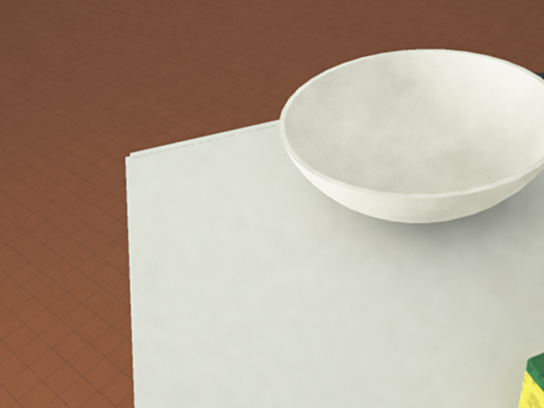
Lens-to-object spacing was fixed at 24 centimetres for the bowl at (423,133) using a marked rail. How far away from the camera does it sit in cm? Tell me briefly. The bowl at (423,133) has a depth from the camera of 24 centimetres.
